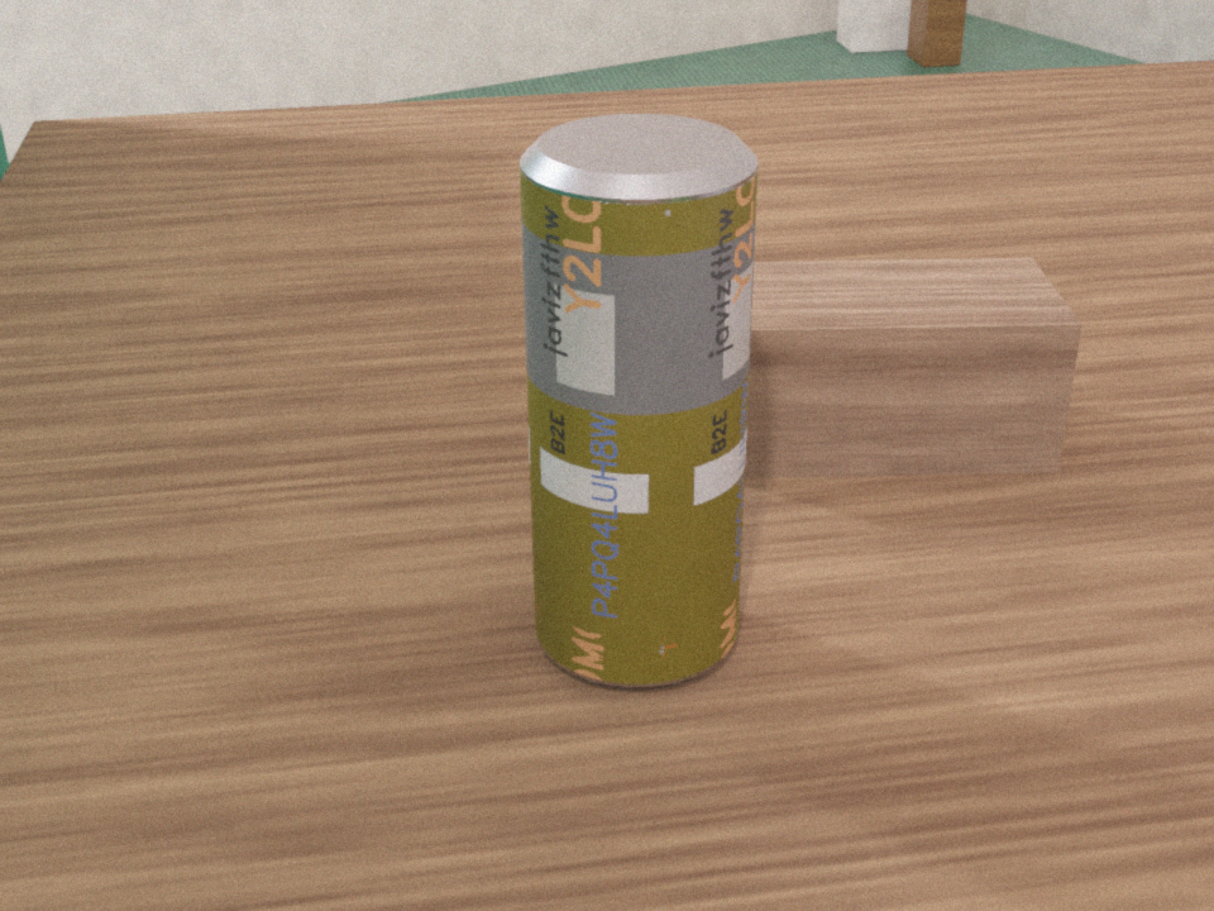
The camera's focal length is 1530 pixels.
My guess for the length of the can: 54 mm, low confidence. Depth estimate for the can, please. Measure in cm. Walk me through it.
Actual span ~ 13.9 cm
Opposite edges: (639, 114), (639, 690)
Span in pixels = 690 - 114 = 576 px
Depth = focal length * actual span / span in pixels = 1530 * 13.9 / 576 = 36.9 cm
